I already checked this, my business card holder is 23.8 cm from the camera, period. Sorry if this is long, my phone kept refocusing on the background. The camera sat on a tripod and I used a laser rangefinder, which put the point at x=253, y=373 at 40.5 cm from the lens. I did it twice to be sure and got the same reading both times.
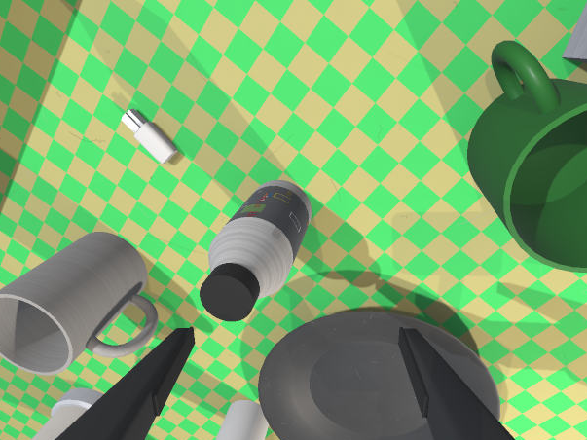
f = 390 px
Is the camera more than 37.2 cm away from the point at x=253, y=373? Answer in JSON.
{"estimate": true}
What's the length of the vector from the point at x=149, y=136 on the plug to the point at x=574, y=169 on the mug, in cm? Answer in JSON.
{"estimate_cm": 31}
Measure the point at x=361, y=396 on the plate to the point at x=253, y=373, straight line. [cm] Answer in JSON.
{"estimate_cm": 11.3}
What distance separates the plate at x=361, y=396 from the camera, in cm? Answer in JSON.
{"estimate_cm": 38.3}
